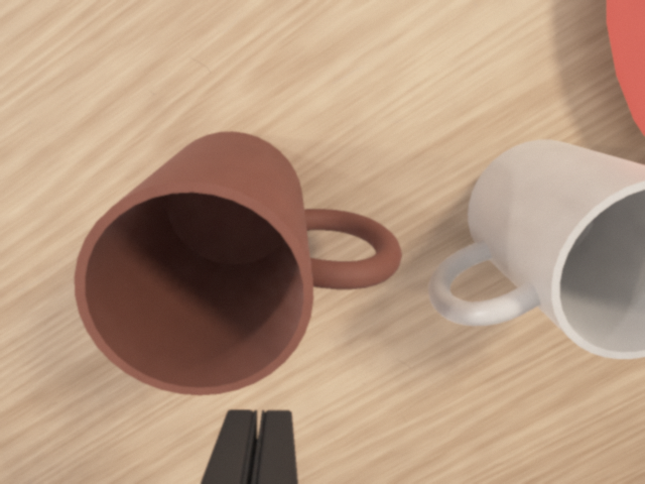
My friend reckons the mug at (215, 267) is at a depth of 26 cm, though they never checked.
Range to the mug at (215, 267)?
24.8 cm
